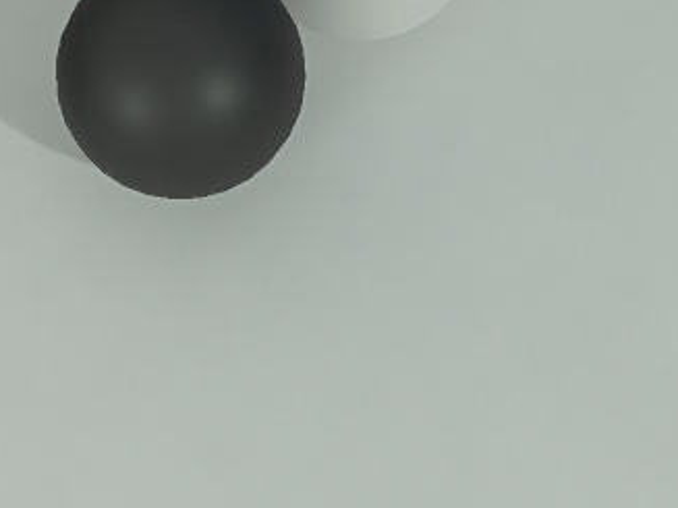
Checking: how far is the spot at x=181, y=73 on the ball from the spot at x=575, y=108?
0.12 meters
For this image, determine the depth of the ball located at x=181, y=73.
1.4 meters
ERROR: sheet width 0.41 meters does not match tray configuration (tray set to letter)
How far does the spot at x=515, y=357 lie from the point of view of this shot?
1.44 meters
